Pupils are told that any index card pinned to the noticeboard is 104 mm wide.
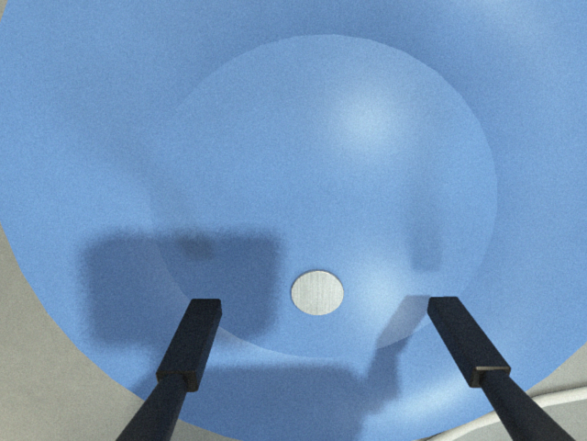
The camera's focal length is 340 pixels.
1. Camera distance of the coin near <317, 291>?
around 130 mm
